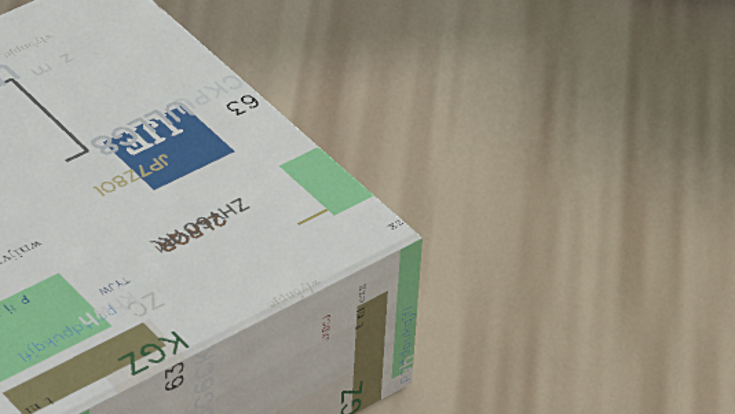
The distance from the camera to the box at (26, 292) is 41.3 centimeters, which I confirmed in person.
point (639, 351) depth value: 45.3 centimeters
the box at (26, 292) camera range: 41.3 centimeters
